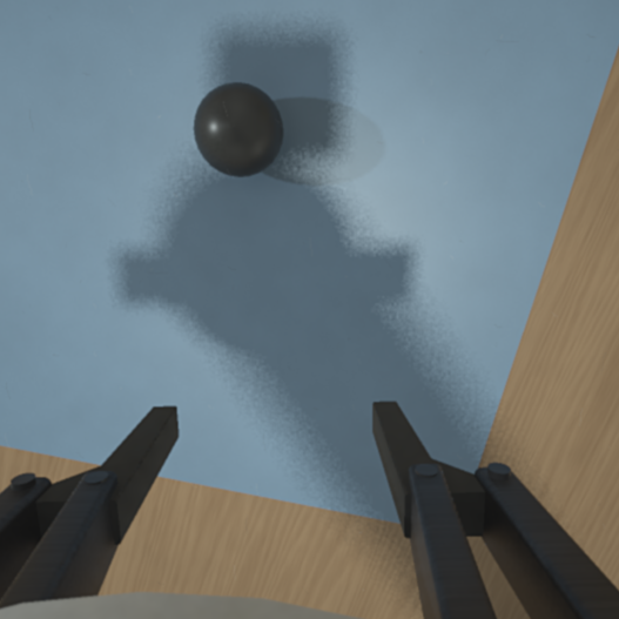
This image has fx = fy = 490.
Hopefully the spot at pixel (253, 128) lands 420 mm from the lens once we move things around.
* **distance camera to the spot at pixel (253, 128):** 215 mm
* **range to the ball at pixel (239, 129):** 214 mm
